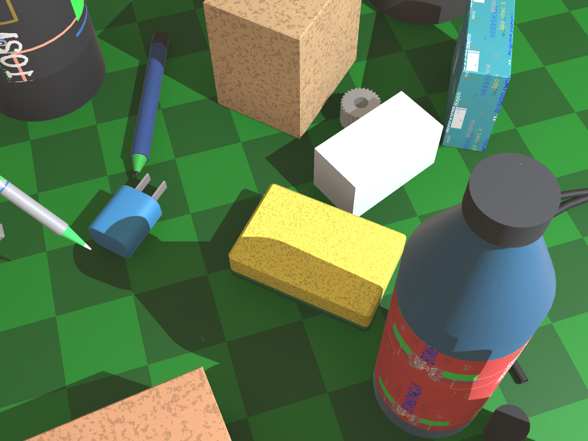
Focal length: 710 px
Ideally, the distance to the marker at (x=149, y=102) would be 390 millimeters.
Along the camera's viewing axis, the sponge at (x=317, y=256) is 415 millimeters out.
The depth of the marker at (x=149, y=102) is 495 millimeters.
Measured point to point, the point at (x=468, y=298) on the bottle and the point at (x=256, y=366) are 177 millimeters apart.
